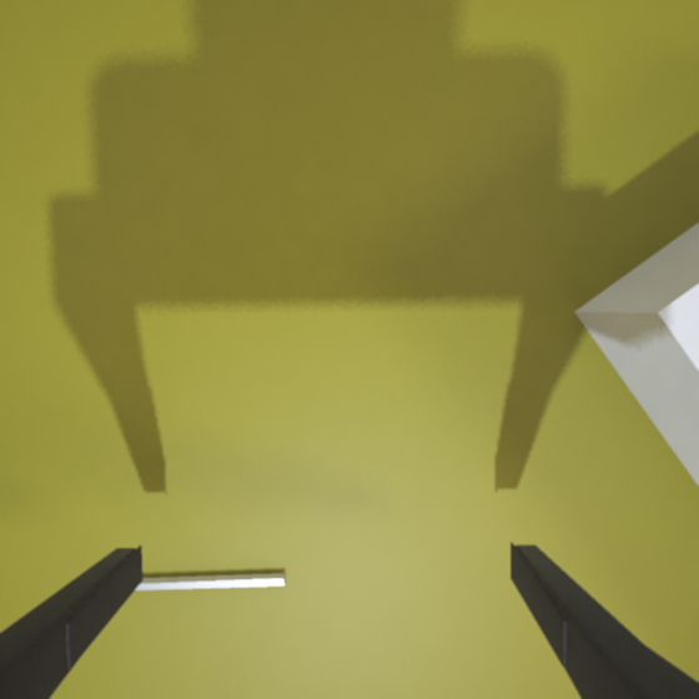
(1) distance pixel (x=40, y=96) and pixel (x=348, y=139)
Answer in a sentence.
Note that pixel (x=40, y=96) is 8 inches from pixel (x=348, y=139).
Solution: I'll go with the given 8 inches.
